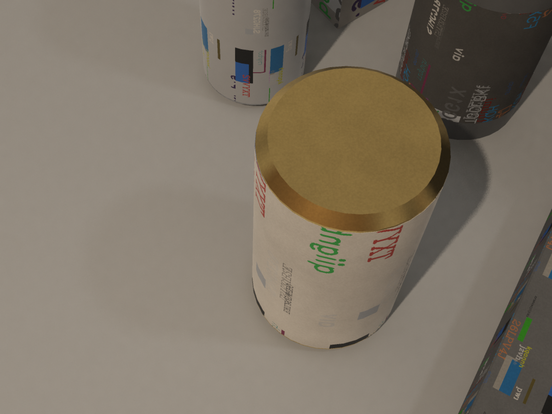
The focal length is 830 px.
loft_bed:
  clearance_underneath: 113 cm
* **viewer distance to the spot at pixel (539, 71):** 45 cm
